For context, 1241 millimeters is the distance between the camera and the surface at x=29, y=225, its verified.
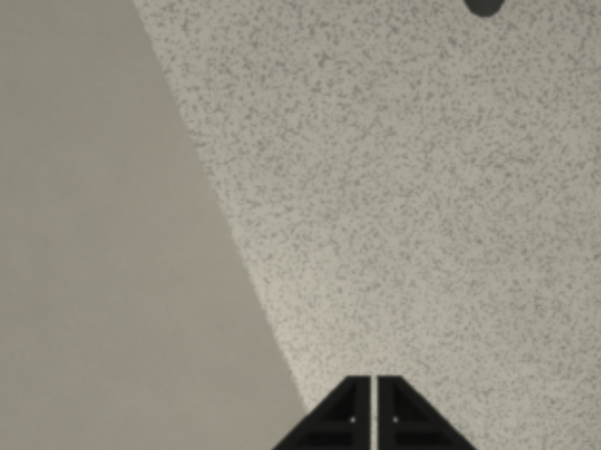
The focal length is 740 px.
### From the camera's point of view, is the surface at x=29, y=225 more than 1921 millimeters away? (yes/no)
no

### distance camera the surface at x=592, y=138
The z-distance from the camera to the surface at x=592, y=138 is 256 millimeters.

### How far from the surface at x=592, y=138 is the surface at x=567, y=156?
Going straight from the surface at x=567, y=156 to the surface at x=592, y=138 covers 11 millimeters.

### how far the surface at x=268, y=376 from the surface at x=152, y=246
The segment joining the surface at x=268, y=376 and the surface at x=152, y=246 has a length of 298 millimeters.

